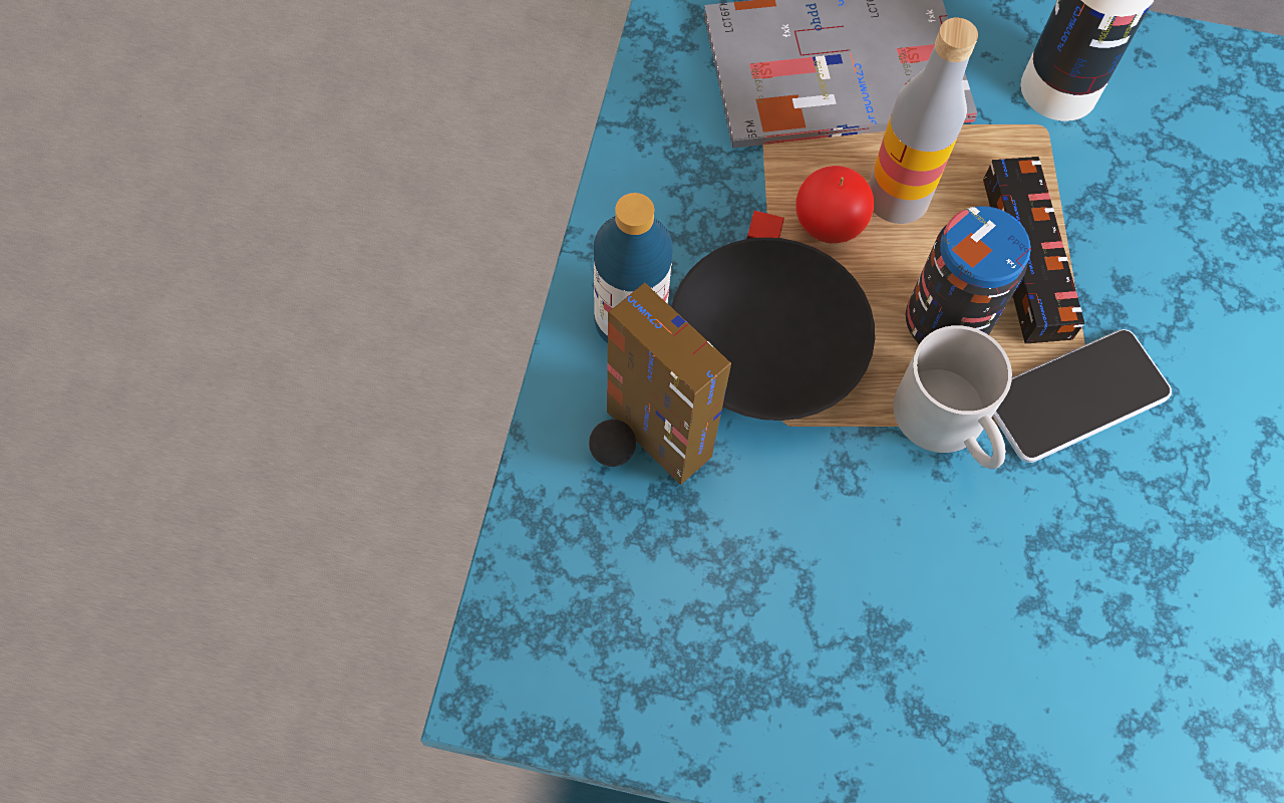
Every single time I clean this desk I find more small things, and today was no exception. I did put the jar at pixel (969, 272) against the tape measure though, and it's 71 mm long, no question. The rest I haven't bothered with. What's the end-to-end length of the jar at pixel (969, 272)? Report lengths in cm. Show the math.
Physical size: about 7.1 cm (your figure)
No estimate is needed, so the answer is 7.1 cm.
